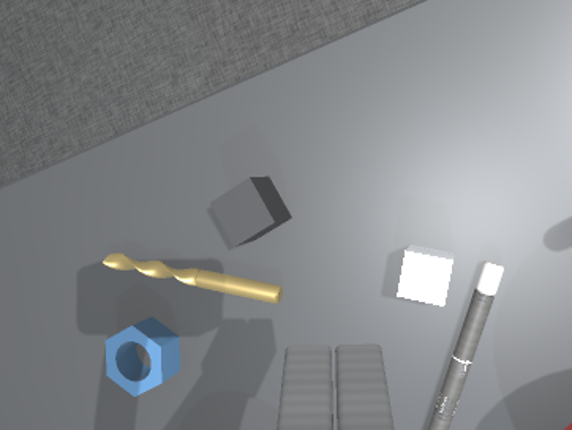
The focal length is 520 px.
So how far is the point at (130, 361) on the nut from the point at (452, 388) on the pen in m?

The straight-line distance between the point at (130, 361) on the nut and the point at (452, 388) on the pen is 0.164 m.

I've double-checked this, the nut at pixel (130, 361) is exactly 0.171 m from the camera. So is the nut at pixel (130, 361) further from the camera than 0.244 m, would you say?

no

